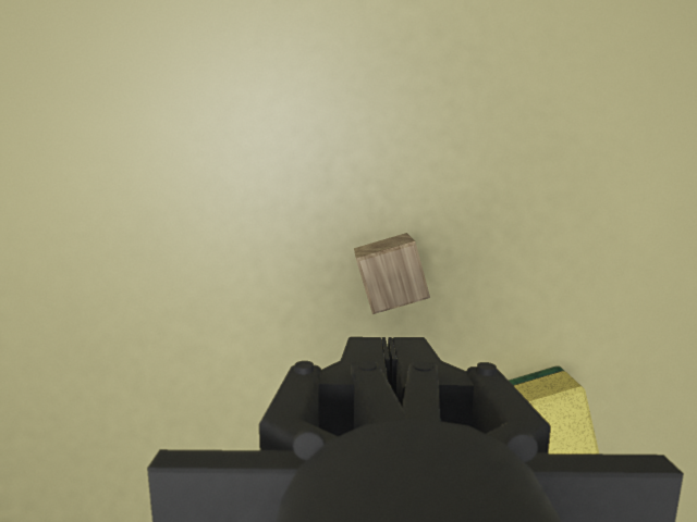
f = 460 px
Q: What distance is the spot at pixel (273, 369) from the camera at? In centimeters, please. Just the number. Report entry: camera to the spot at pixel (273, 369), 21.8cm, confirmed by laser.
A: 21.8
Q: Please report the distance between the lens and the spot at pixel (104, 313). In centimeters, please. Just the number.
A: 21
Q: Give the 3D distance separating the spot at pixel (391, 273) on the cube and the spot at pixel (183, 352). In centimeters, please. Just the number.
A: 10.6
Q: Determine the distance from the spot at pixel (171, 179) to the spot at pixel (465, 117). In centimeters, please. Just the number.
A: 12.9
